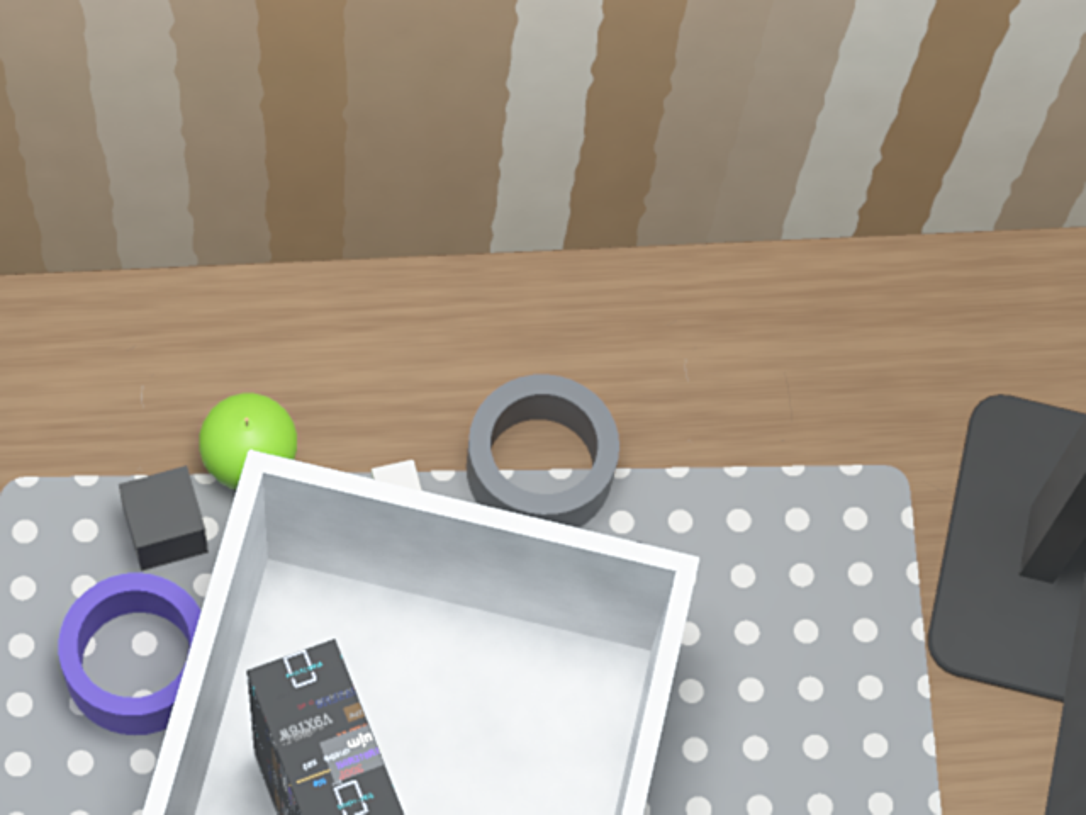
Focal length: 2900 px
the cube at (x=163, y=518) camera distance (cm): 199
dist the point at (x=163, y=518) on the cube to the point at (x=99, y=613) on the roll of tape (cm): 8
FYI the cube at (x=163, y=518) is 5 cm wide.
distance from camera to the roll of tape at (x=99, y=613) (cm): 204
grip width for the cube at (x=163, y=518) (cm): 5
